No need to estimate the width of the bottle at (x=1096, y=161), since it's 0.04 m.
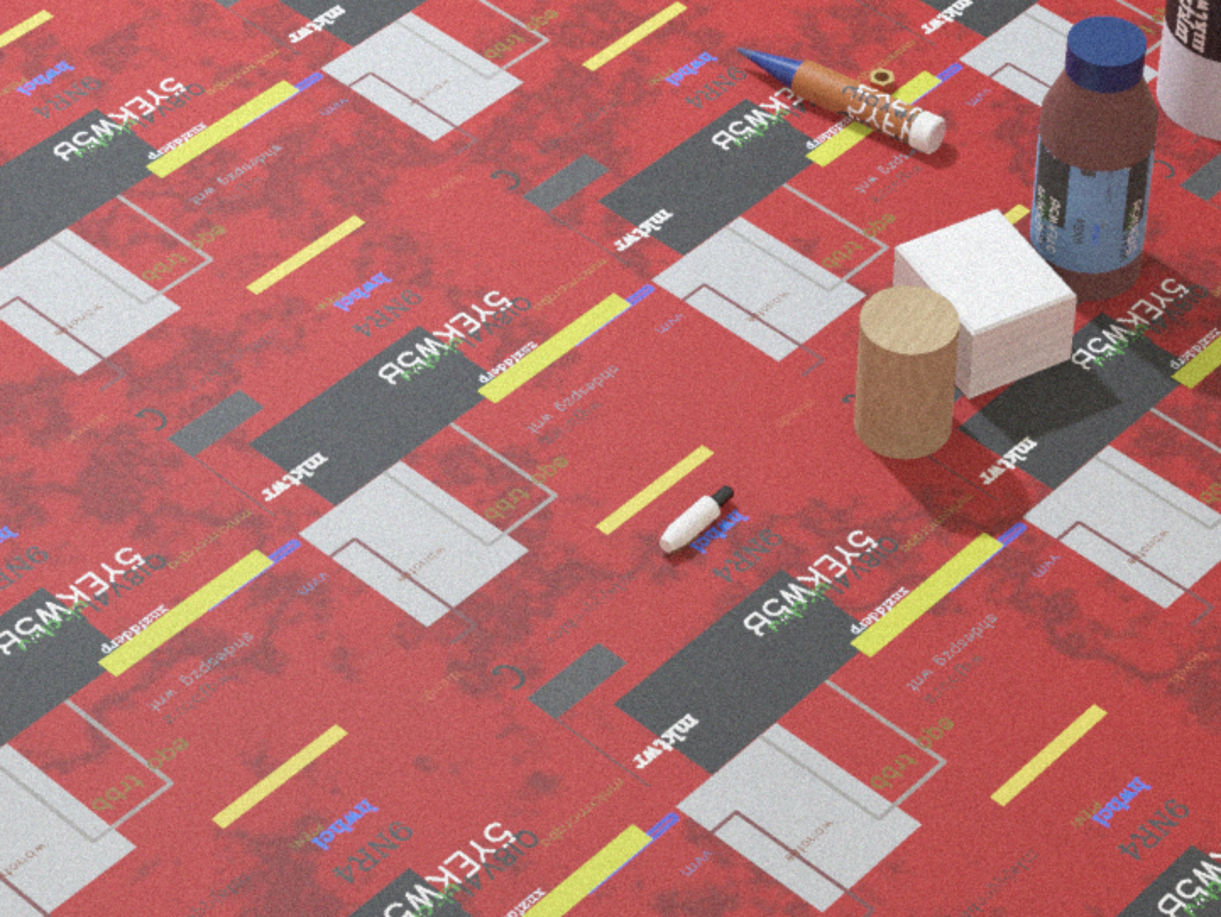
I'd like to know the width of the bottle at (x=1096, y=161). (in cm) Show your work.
Physical size = 4.0 cm (from the question)
So the width is 4.0 cm.
